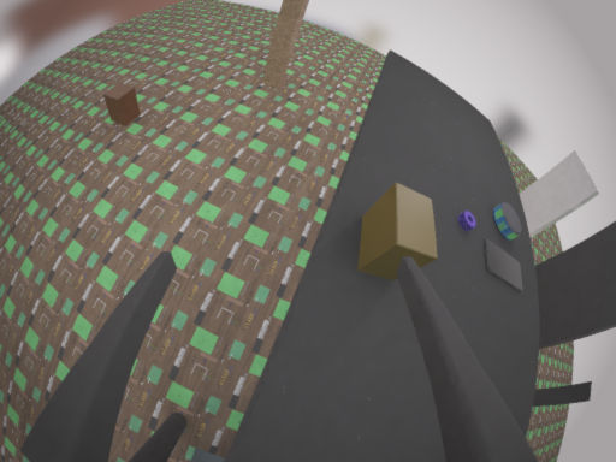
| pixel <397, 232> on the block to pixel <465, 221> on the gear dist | 24.5 cm. |
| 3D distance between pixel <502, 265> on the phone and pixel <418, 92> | 55.5 cm. |
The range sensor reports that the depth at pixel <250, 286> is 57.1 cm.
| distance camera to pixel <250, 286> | 57.1 cm. |
